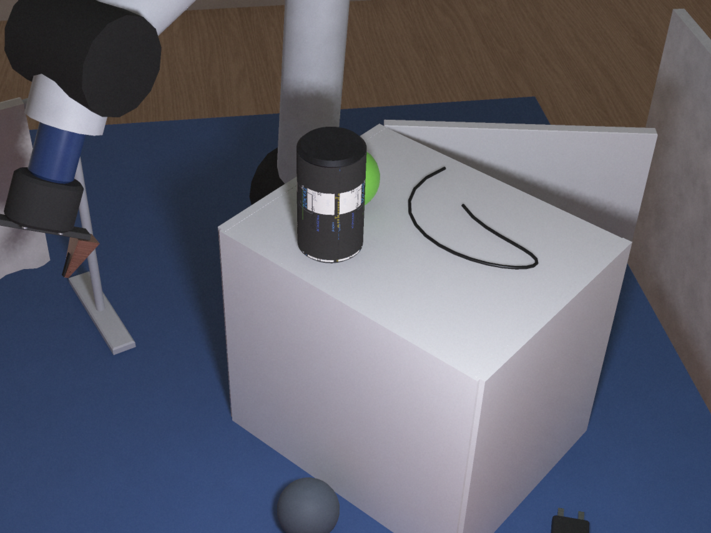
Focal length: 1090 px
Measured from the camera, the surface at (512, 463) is 1.124 m away.
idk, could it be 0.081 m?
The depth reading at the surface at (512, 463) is 1.124 m.
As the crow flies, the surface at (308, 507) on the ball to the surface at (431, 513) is 0.127 m.
